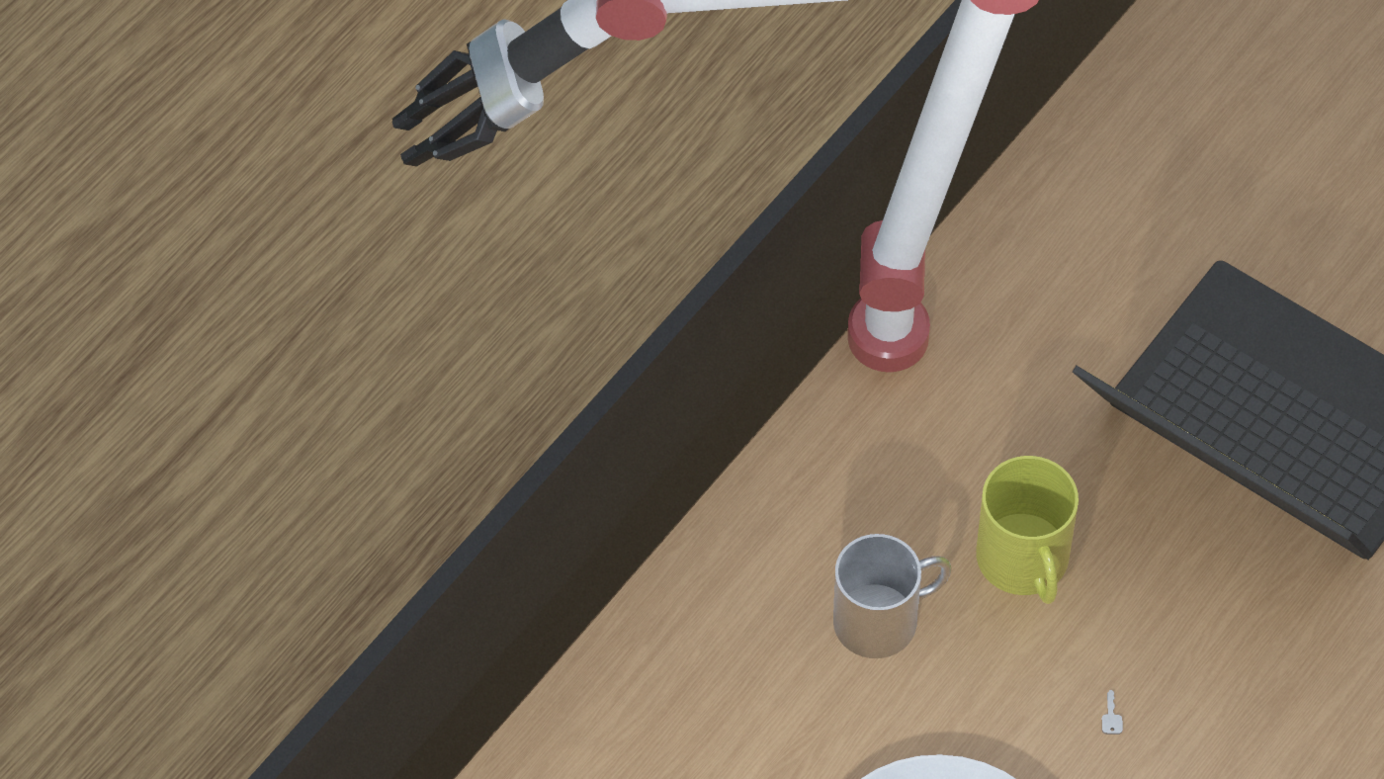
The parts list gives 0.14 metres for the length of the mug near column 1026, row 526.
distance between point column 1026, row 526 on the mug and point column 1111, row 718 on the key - 0.23 metres
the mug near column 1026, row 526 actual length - 0.14 metres
